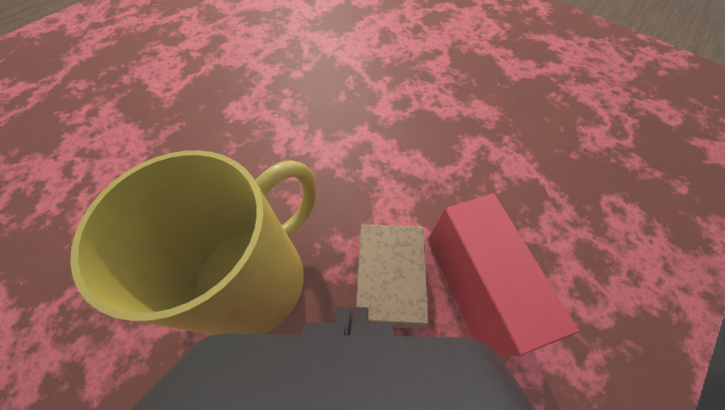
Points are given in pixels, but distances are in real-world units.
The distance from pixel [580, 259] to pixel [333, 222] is 205 mm.
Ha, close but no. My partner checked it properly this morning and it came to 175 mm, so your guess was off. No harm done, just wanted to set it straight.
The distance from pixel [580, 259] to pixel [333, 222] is 175 mm.
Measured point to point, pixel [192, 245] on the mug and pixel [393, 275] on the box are 124 mm apart.
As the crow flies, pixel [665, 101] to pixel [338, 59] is 312 mm.
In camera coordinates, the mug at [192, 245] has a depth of 185 mm.
